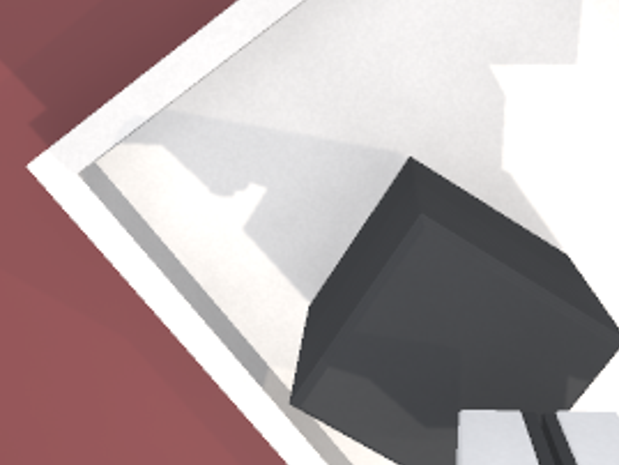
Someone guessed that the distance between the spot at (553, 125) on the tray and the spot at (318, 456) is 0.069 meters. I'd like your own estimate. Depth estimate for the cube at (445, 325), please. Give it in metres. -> 0.1 meters
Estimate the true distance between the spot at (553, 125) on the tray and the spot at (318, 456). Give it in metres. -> 0.077 meters
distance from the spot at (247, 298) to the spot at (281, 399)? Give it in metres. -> 0.021 meters
